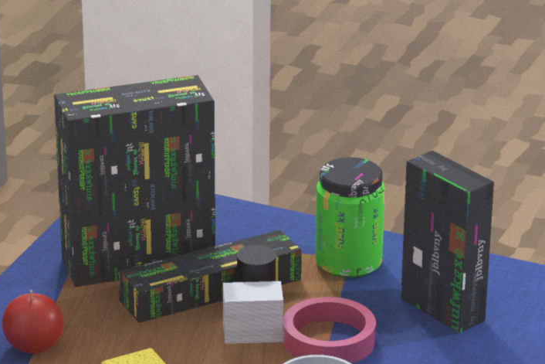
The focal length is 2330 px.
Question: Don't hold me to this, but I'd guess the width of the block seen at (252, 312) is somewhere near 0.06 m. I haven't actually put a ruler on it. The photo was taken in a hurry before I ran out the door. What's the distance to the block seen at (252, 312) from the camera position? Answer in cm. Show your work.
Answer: Actual size ≈ 6.2 cm
Endpoints: (223, 313), (283, 311)
Size in the image = √((283 - 223)² + (313 - 311)²) = 60 px
Distance = focal length × actual size / size in the image = 2330 × 6.2 / 60 = 240.8 cm
